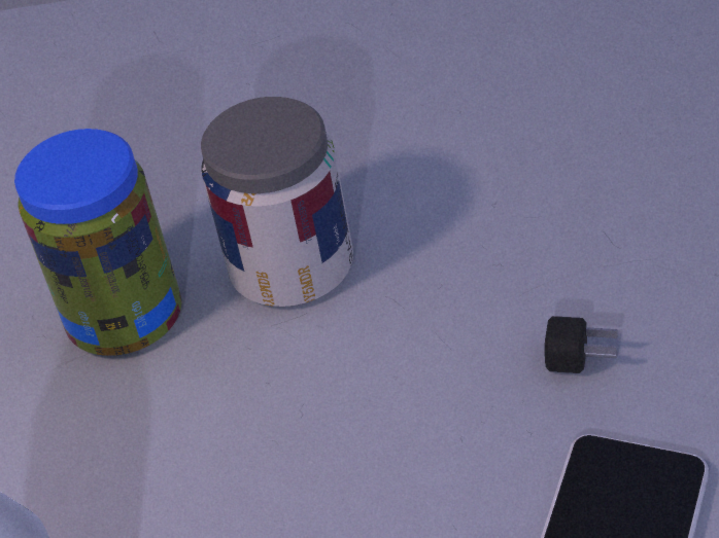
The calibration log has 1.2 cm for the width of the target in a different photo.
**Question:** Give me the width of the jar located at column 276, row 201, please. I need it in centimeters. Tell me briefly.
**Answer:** Approximately 7.8 cm.

